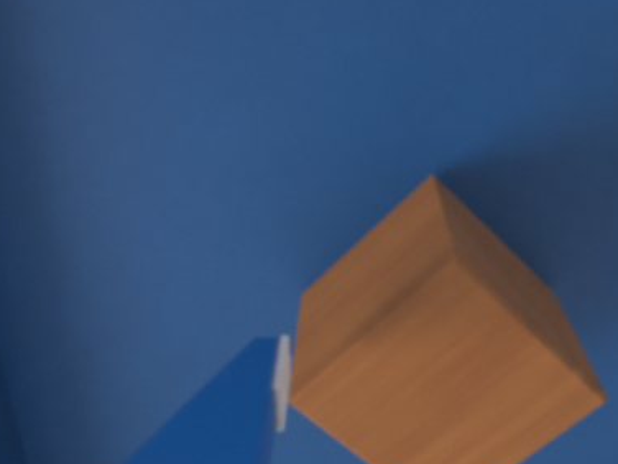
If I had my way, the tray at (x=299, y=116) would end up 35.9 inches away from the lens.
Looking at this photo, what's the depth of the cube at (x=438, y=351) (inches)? 5.4
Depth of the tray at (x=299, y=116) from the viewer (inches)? 6.5
